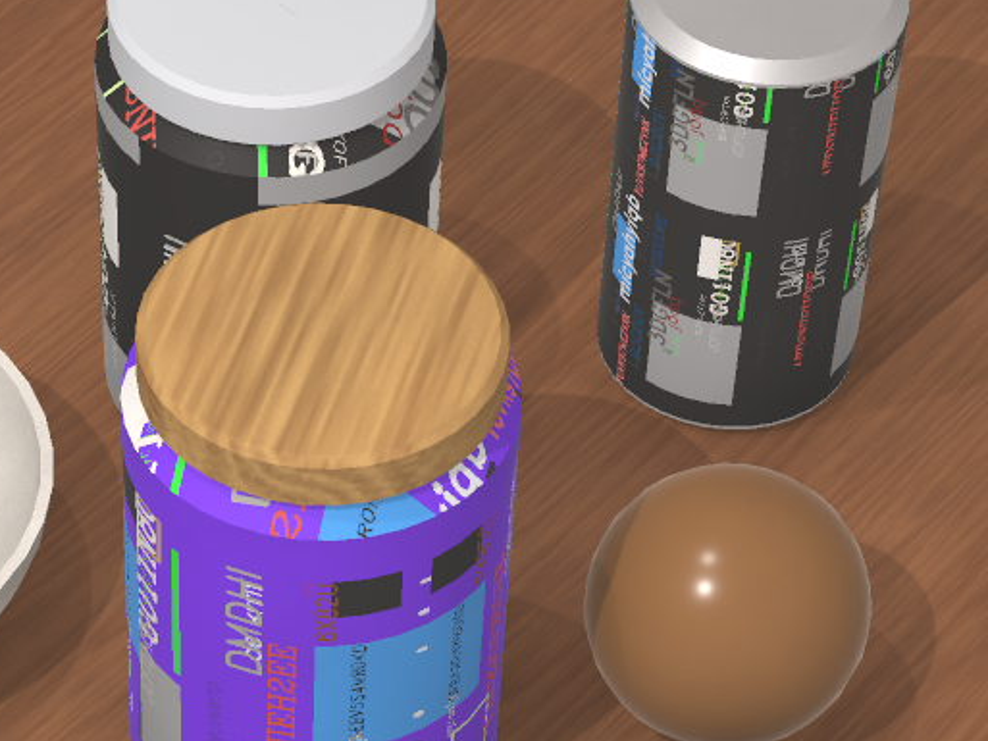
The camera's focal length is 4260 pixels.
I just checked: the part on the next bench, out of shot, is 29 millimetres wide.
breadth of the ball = 66 millimetres
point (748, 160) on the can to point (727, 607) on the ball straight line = 115 millimetres
